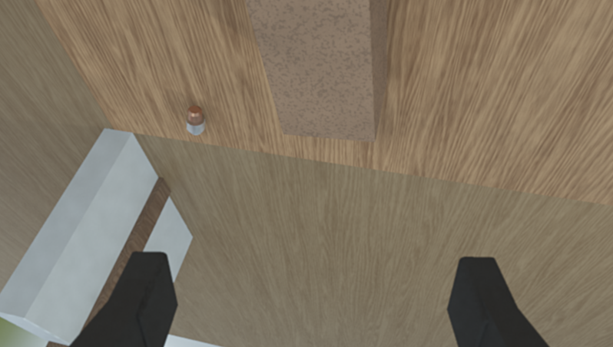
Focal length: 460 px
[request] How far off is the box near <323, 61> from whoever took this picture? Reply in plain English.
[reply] About 28.9 cm from the camera.
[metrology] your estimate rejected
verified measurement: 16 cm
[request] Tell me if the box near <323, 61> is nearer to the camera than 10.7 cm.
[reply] No
